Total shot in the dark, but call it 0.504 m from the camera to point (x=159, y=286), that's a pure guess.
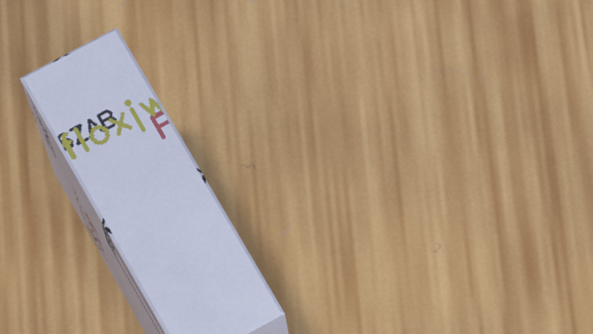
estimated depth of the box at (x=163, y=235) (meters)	0.729
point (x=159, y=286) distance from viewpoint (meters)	0.725
